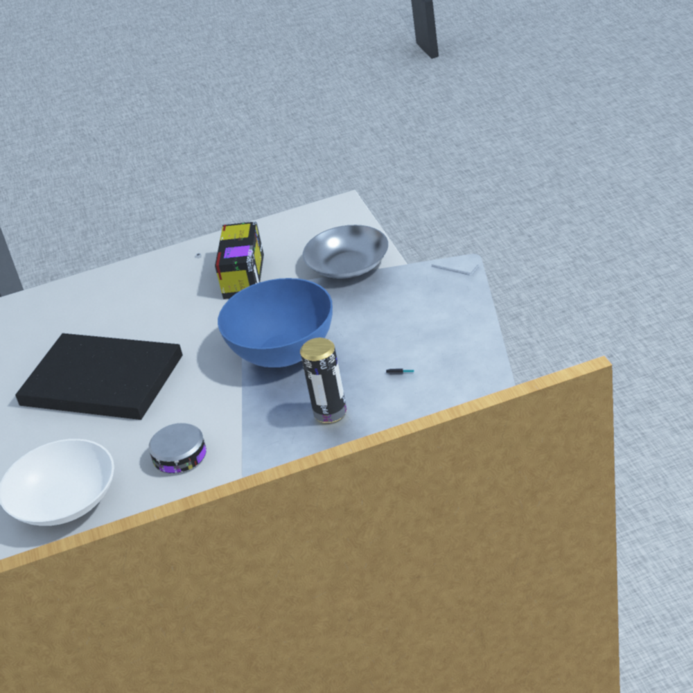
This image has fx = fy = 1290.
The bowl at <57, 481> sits 7 ft from the camera.
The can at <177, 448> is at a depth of 6 ft.
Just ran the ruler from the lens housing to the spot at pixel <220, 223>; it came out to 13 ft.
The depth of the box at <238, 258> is 7 ft.
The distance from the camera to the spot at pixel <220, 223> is 13 ft.
